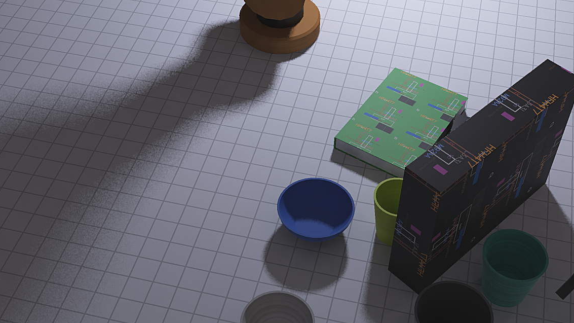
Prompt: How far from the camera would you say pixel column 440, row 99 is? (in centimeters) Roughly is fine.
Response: 130 cm

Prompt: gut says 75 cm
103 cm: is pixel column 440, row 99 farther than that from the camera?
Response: Yes

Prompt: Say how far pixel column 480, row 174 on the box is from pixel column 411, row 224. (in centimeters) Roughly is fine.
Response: 10 cm

